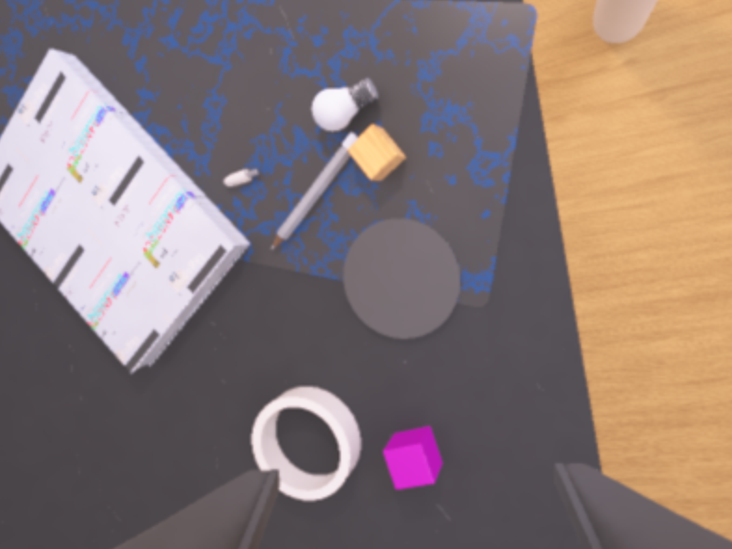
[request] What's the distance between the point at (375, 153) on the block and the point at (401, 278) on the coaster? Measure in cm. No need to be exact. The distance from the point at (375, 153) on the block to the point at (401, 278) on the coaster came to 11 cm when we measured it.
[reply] 11 cm
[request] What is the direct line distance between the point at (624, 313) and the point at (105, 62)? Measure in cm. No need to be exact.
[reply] 100 cm
